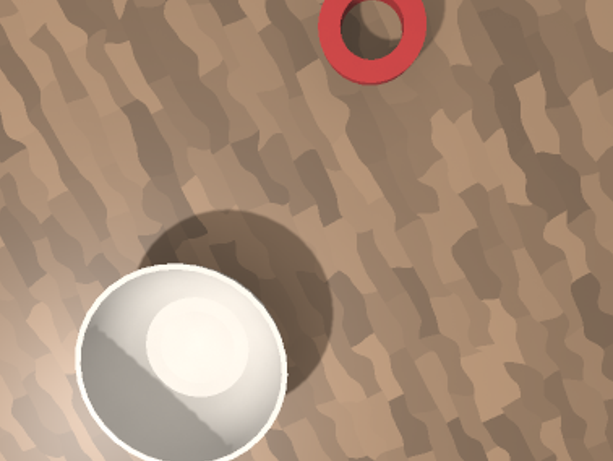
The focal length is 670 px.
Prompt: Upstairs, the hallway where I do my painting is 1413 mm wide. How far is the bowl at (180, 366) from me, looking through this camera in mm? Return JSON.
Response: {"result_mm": 393}

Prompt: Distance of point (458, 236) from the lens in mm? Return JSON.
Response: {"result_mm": 375}

